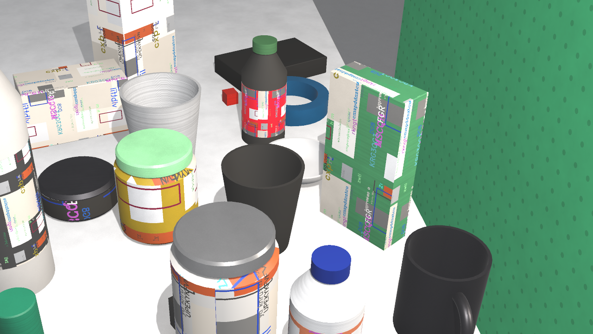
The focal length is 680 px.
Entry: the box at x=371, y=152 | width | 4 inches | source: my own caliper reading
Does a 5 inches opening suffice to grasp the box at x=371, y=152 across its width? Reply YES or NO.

YES.

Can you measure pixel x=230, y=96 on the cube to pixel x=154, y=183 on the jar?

13 inches.

